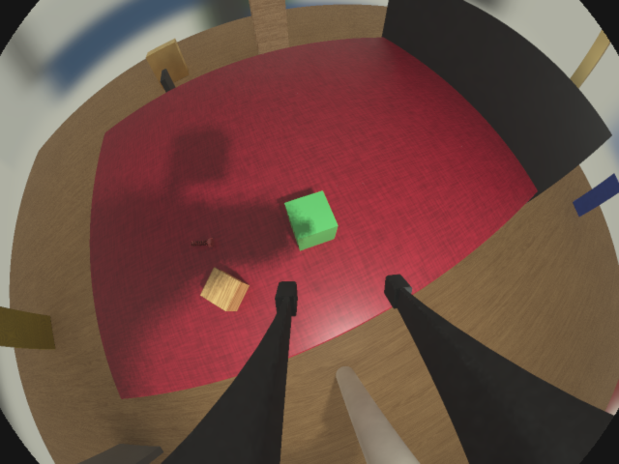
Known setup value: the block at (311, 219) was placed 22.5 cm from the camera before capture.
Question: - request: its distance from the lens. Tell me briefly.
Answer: Based on your figure, 22.5 cm.

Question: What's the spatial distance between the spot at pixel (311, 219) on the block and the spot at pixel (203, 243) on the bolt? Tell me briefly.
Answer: Straight line: 14.1 cm.

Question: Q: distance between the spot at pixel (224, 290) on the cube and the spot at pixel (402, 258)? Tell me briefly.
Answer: I get 20.7 cm.

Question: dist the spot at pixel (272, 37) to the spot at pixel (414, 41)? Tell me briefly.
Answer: I get 147.6 cm.

